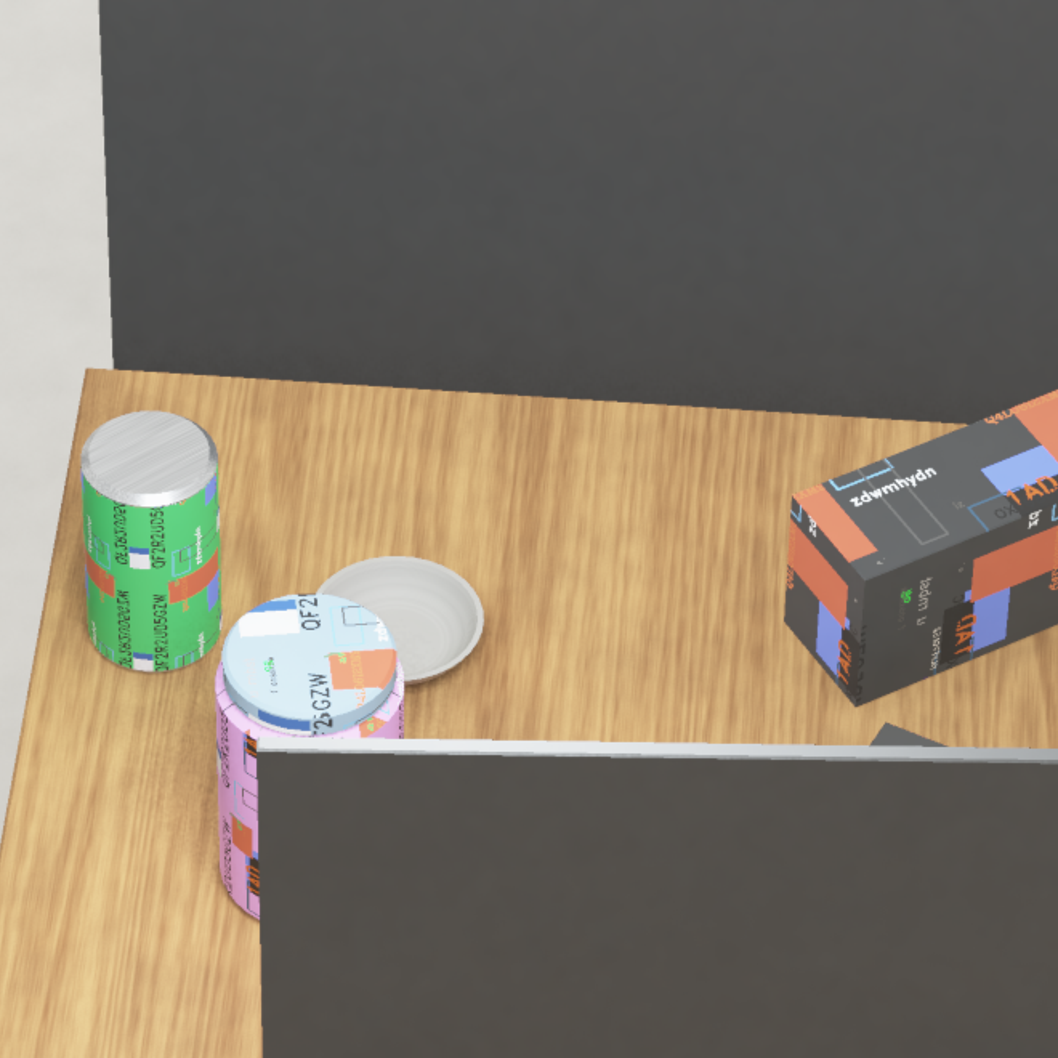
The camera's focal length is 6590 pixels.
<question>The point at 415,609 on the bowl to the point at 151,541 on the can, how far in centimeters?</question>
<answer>16</answer>
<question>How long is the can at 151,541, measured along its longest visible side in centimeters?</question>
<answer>13</answer>
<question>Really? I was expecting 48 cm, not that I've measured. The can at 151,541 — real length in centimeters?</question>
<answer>13</answer>
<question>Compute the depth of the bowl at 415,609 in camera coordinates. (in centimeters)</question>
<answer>326</answer>
